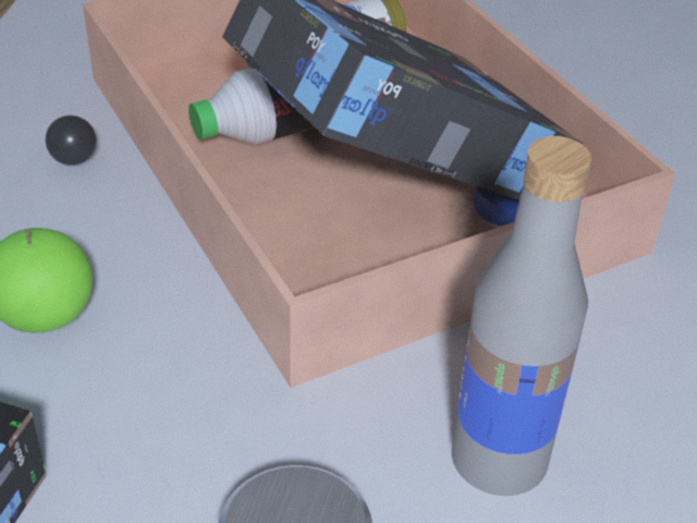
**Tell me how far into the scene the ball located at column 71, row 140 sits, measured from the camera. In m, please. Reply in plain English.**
The ball located at column 71, row 140 sits about 0.855 m away.

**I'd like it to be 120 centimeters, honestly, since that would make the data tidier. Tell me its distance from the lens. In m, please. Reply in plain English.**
Maybe 0.855 m.

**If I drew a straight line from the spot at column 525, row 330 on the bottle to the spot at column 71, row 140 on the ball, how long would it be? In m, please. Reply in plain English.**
Estimated: 0.439 m.

